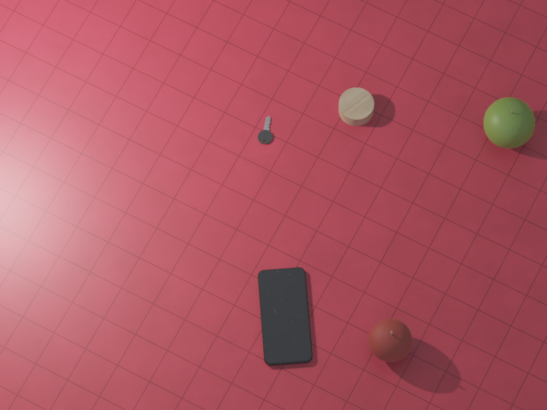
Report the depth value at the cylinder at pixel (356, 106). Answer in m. 3.2
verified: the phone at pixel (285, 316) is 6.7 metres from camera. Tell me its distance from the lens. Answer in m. 6.7
